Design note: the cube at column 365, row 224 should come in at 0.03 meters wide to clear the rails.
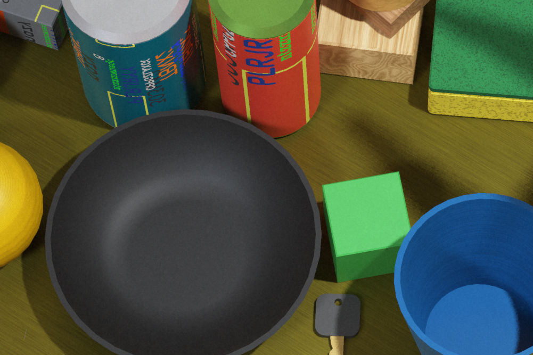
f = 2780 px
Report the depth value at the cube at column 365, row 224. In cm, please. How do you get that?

Actual size ≈ 4.2 cm
Edges: (328, 234), (408, 219)
Size in pixels = √((408 − 328)² + (234 − 219)²) = 81 px
Distance from the camera = focal length × actual size / size in pixels = 2780 × 4.2 / 81 = 144.1 cm
